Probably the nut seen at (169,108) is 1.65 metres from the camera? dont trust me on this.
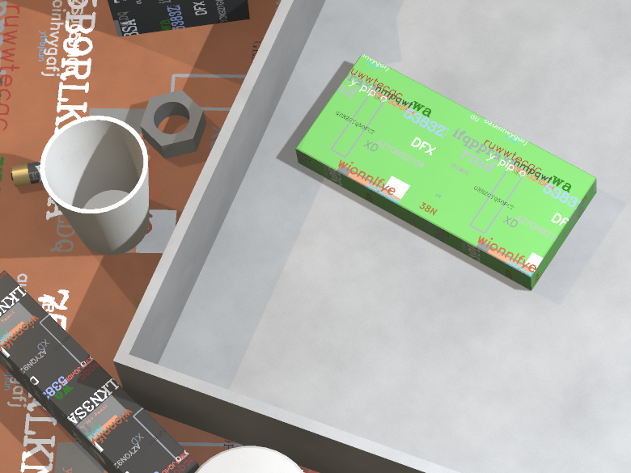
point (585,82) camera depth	2.22 metres.
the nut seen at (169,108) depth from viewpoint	2.23 metres.
